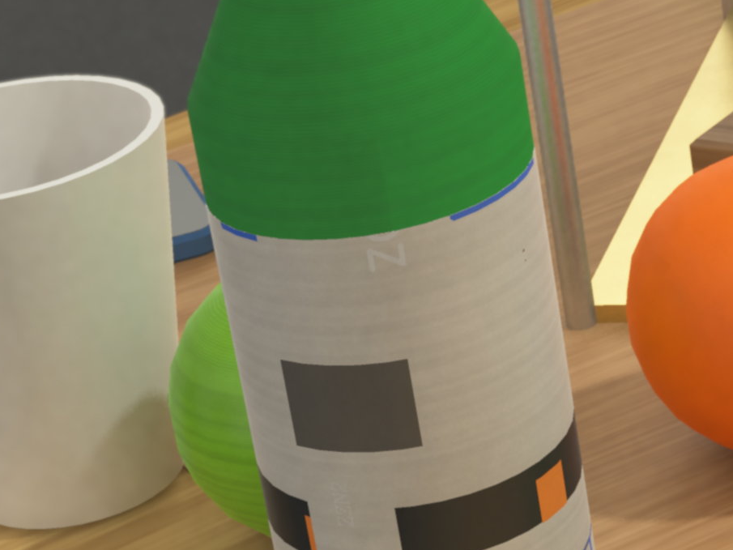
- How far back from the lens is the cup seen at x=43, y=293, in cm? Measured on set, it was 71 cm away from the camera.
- 71cm
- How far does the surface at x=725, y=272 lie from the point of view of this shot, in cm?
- around 68.1cm
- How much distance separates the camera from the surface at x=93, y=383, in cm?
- around 72.6cm
